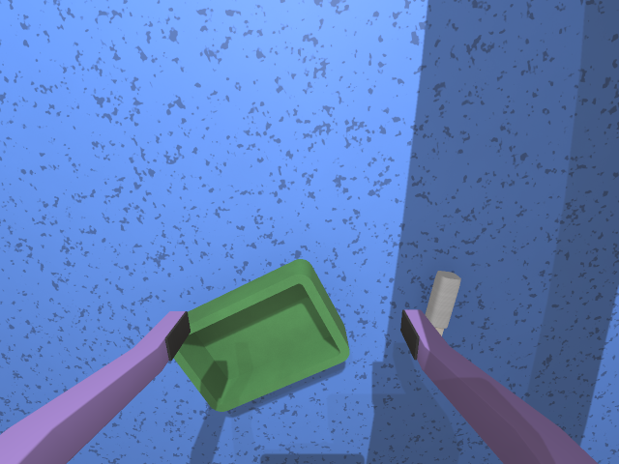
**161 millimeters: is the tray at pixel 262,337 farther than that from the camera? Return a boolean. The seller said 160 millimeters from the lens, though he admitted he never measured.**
True.

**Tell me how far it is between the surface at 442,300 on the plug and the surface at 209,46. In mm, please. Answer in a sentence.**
From the surface at 442,300 on the plug to the surface at 209,46 it is 227 millimeters.

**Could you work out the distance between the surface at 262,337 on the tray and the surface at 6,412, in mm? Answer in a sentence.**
As the crow flies, the surface at 262,337 on the tray to the surface at 6,412 is 243 millimeters.

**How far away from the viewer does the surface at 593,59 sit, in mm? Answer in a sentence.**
Measured from the camera, the surface at 593,59 is 174 millimeters away.

